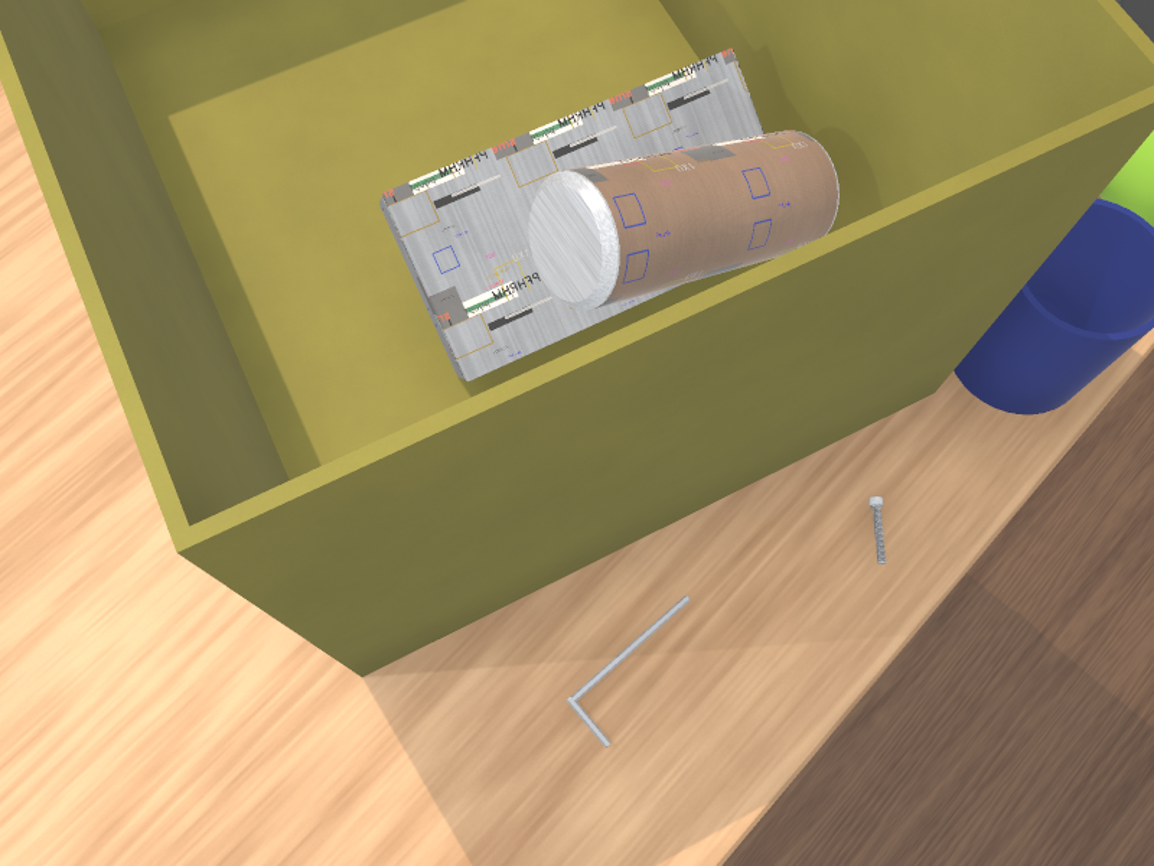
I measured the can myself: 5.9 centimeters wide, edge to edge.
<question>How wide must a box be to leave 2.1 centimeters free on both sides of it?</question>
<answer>10.1 centimeters.</answer>
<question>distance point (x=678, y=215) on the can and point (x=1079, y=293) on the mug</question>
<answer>26.8 centimeters.</answer>
